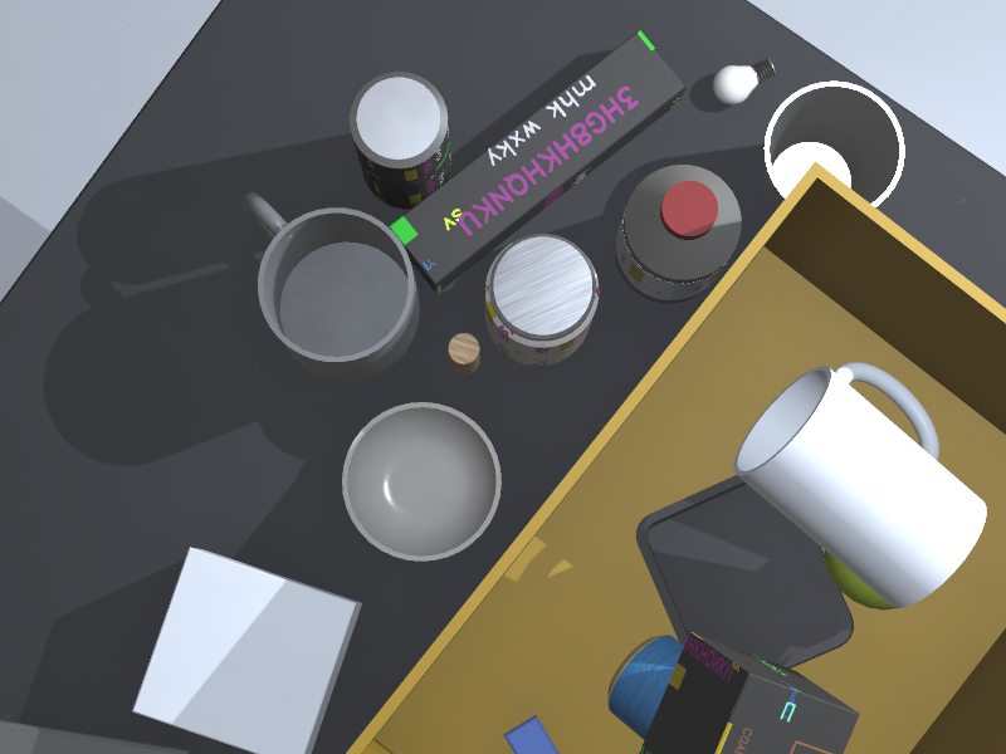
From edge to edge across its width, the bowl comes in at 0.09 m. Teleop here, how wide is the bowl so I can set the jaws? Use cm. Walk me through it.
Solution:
Actual span = 9.0 cm (given)
No estimate is needed, so the answer is 9.0 cm.
